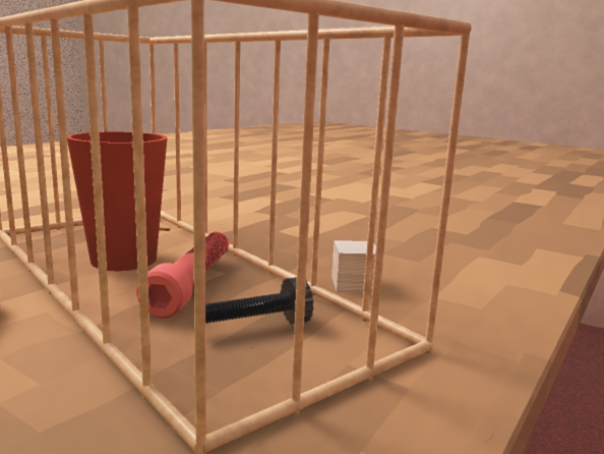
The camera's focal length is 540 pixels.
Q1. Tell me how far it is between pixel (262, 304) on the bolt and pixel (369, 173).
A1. It comes to 59.1 cm.

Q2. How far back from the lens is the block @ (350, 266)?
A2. It's roughly 38.7 cm from the lens.

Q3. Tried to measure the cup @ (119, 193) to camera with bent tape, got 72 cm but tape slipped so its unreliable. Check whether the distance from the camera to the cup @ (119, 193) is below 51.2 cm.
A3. yes

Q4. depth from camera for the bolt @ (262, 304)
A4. The depth is 32.5 cm.

